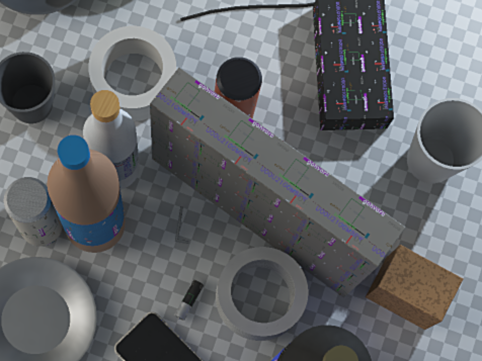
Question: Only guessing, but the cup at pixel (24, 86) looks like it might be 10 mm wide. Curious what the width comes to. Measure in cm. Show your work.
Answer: Depth: about 122.0 cm
Edge pixels: (2, 60), (50, 109)
Apparent span = sqrt((50 - 2)^2 + (109 - 60)^2) = 69 px
Focal length: about 1000 px
Real span = depth * apparent span / focal length = 122.0 * 69 / 1000 = 8.4 cm
